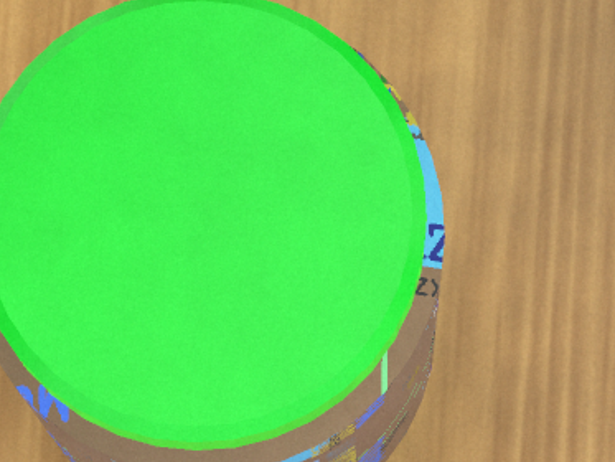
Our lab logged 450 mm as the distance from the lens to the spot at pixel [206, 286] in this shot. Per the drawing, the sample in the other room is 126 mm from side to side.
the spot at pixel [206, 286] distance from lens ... 450 mm
